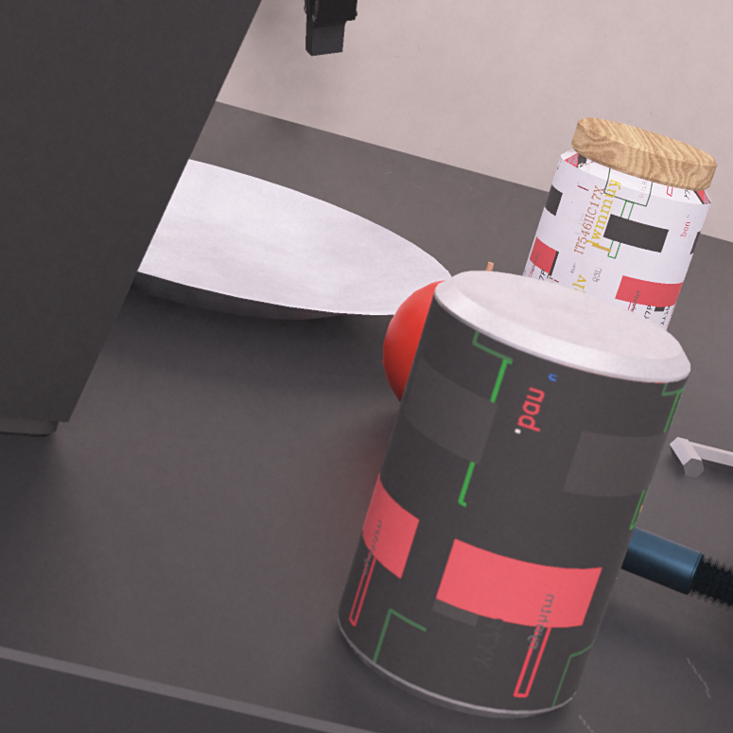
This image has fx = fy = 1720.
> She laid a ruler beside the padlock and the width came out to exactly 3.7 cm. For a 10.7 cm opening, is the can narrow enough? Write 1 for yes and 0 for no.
1
